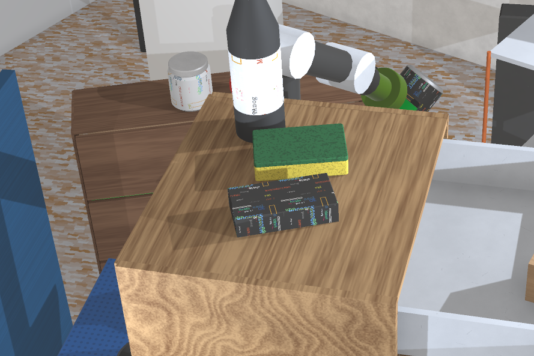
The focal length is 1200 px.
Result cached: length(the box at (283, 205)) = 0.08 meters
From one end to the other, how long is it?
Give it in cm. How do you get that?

True span = 8.0 cm (from the question)
No estimate is needed, so the answer is 8.0 cm.
